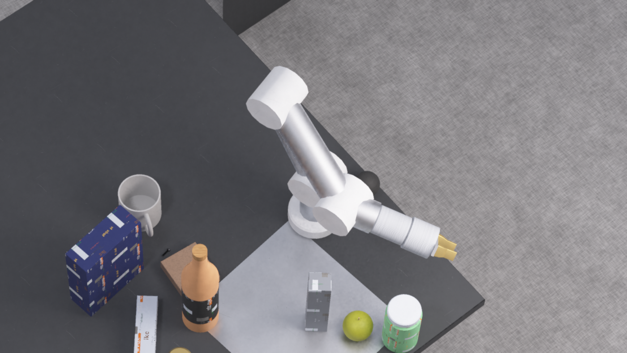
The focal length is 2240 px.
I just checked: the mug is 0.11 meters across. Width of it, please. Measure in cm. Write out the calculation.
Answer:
Actual span ≈ 11.0 cm (given)
No estimate is needed, so the answer is 11.0 cm.
